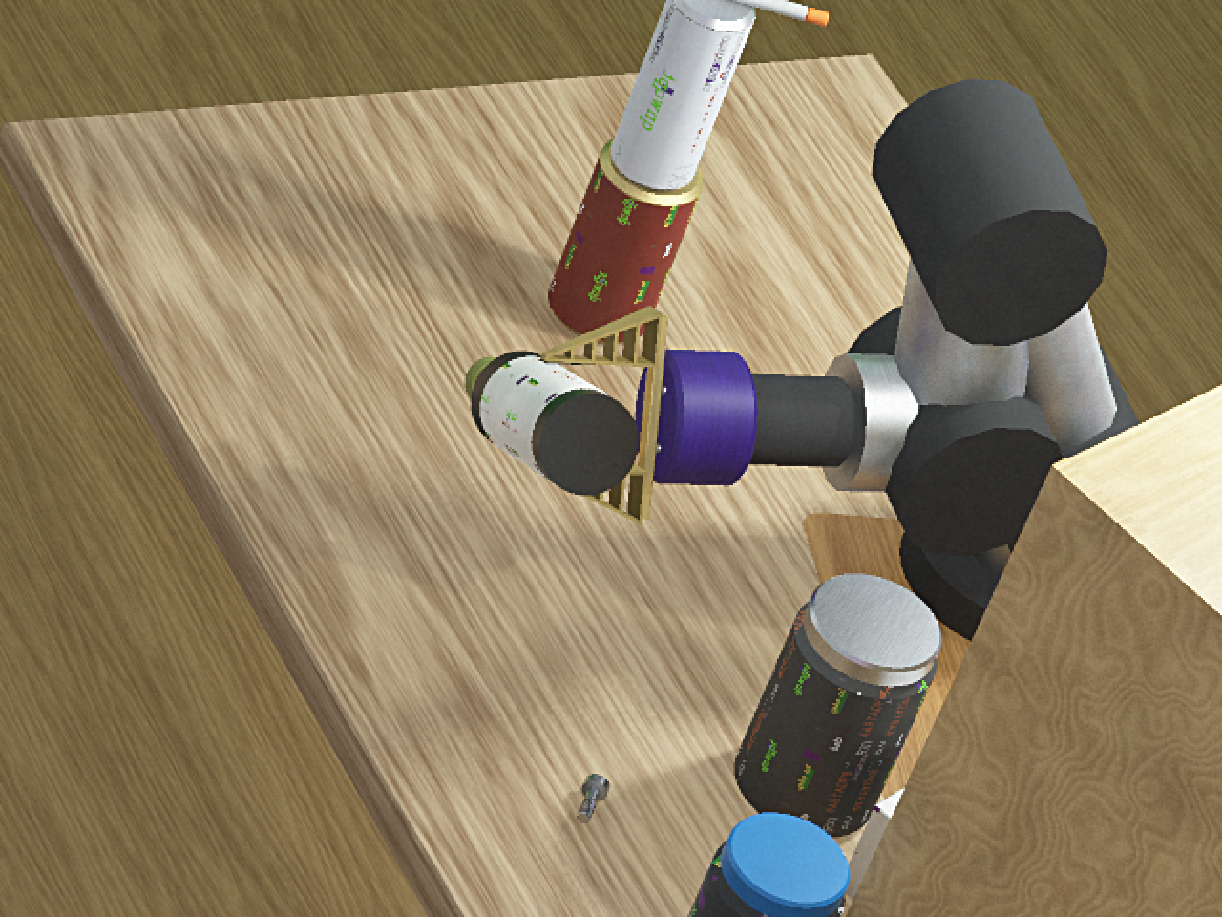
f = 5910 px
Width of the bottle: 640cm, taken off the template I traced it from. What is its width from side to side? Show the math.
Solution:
640cm can't be right, so I'll go by the picture.
Distance from the camera ~ 331.0 cm
Edges: (521, 462), (577, 377)
Apparent size = sqrt((577 - 521)**2 + (462 - 377)**2) = 102 px
Real size = distance from the camera * apparent size / focal length = 331.0 * 102 / 5910 = 5.7 cm
